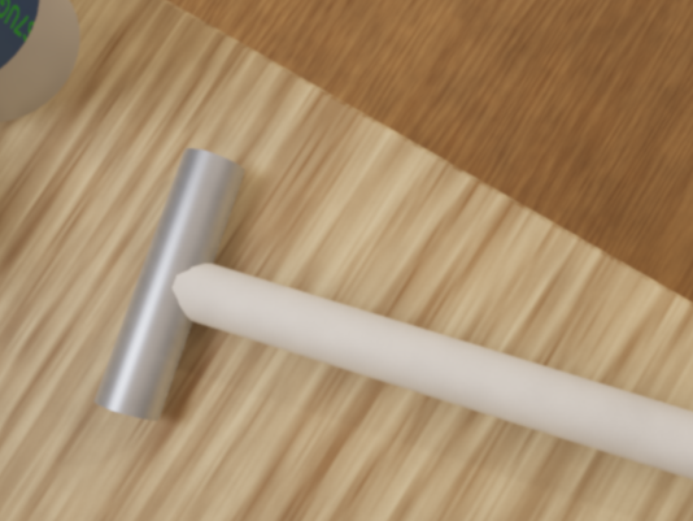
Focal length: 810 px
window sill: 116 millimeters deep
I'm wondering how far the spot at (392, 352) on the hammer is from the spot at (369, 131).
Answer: 102 millimeters
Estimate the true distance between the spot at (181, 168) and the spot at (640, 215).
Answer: 891 millimeters
